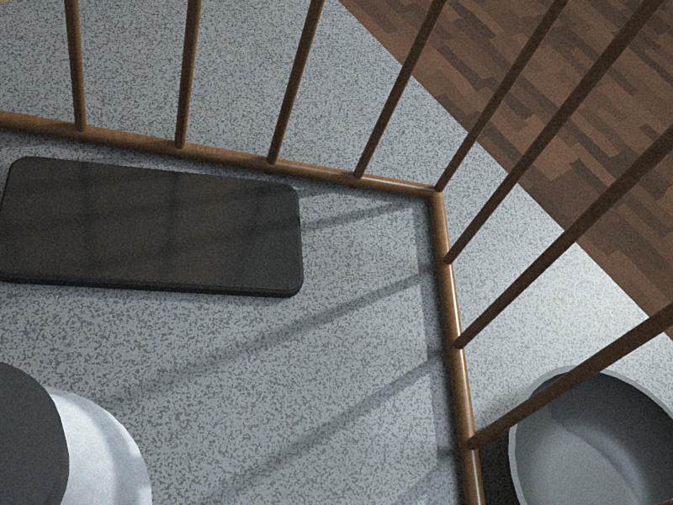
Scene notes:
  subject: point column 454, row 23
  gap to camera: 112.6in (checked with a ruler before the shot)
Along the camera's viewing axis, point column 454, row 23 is 112.6in out.
